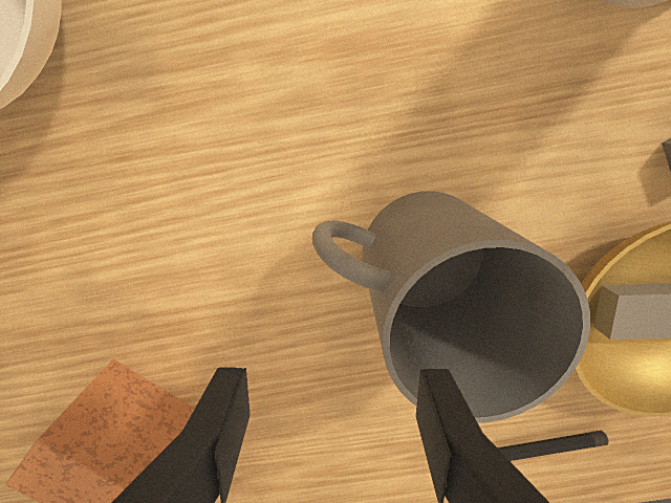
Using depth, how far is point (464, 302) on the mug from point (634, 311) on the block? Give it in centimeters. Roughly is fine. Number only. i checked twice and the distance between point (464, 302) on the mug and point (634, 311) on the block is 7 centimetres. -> 7
